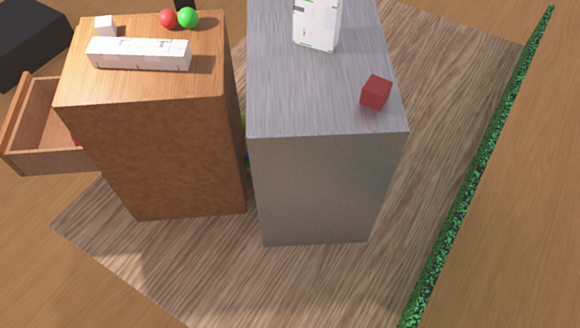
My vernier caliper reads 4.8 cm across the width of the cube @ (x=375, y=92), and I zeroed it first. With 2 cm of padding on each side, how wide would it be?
It works out to 8.8 cm.
